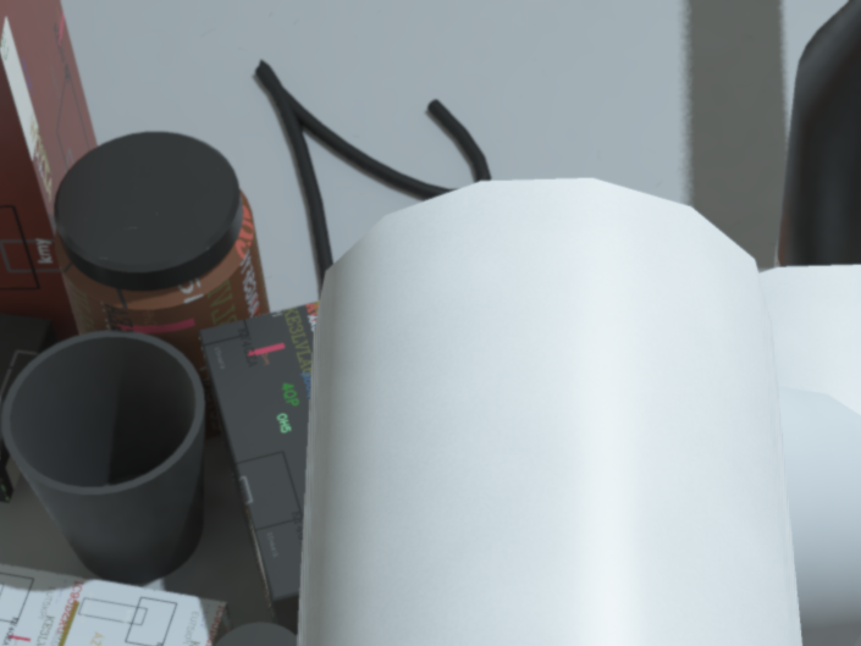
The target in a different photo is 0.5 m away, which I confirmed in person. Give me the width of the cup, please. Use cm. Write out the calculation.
Distance ≈ 82.5 cm
Edges: (12, 457), (203, 457)
Apparent span = 203 − 12 = 191 px
Focal length ≈ 2280 px
Actual span = distance × apparent span ÷ focal length = 82.5 × 191 ÷ 2280 = 6.9 cm
